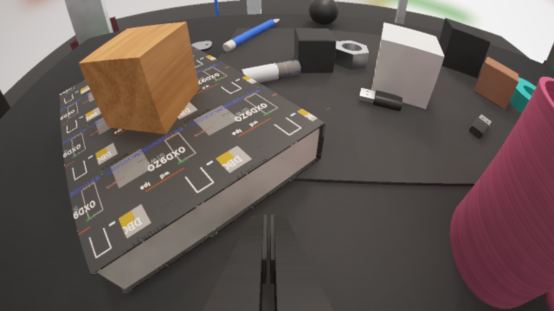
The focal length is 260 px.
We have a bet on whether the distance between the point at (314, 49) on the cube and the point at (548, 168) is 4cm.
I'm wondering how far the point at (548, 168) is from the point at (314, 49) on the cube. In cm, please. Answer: 19.4cm
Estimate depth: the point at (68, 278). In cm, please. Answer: 10.1cm
